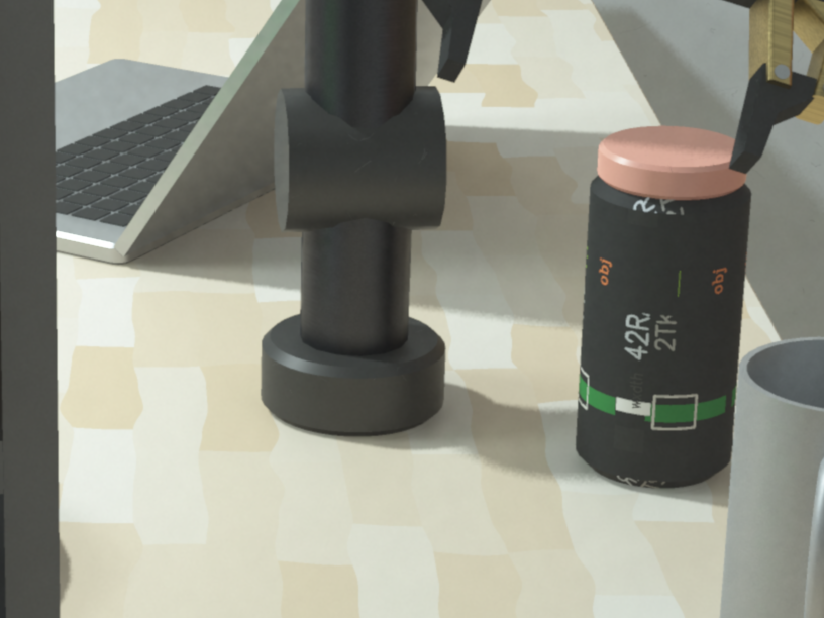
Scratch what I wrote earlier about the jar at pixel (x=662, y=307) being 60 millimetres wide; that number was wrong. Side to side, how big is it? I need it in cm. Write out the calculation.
Depth ~ 131.3 cm
Edges: (584, 301), (741, 312)
Size in pixels = sqrt((741 - 584)**2 + (312 - 301)**2) = 157 px
Focal length ~ 2960 px
Real size = depth * size in pixels / focal length = 131.3 * 157 / 2960 = 7.0 cm
